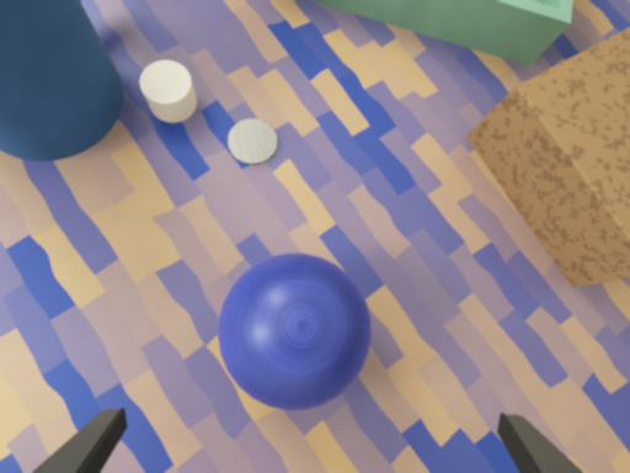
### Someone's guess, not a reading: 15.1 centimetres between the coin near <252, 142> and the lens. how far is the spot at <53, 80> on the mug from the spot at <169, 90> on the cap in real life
Roughly 4.7 centimetres.

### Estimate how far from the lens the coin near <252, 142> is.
Roughly 19.6 centimetres.

